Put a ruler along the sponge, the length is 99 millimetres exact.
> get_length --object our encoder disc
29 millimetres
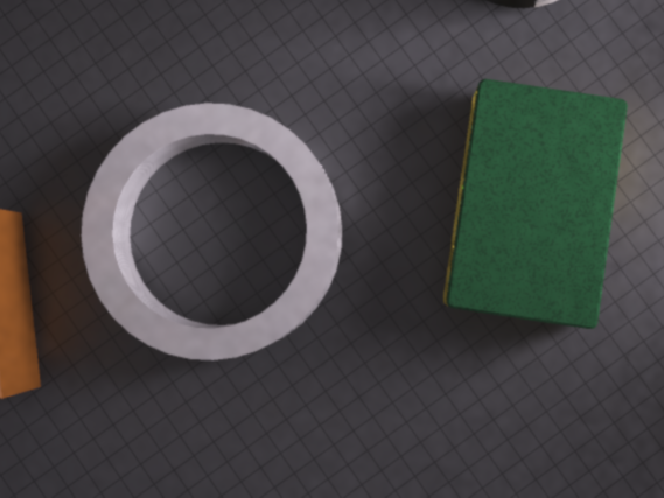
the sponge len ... 99 millimetres
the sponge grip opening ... 66 millimetres
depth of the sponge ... 412 millimetres
